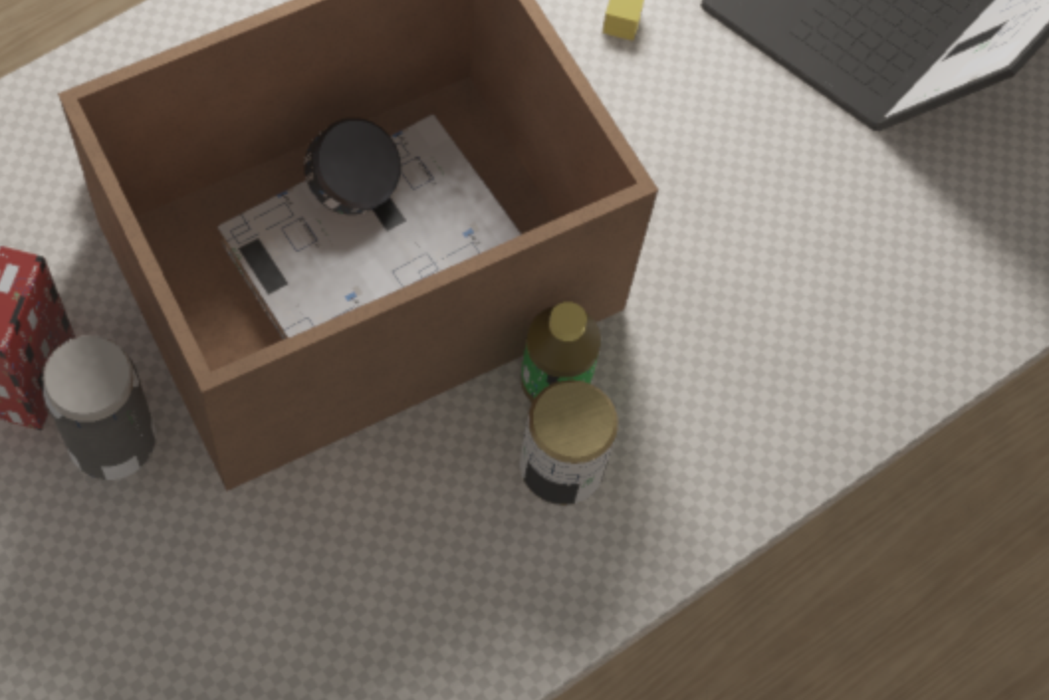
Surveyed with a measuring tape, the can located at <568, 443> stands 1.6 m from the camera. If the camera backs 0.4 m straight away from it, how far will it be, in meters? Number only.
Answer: 2
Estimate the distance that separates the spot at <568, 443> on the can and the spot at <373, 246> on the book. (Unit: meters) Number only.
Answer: 0.32
